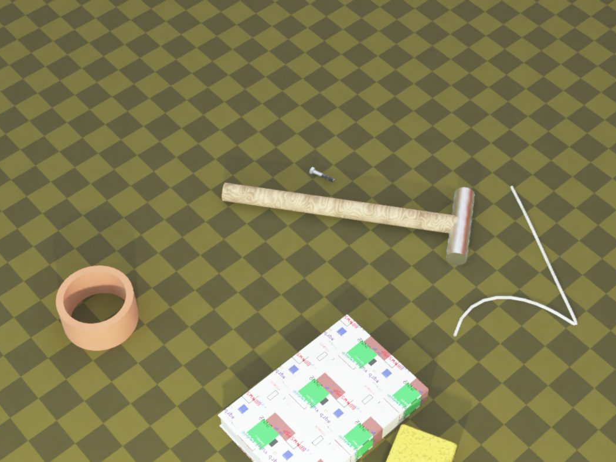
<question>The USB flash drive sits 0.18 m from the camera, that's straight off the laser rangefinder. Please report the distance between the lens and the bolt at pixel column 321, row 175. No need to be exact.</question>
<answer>It's about 1.49 m away.</answer>
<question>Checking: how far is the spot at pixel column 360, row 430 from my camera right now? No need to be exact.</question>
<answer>It's roughly 1.23 m from the lens.</answer>
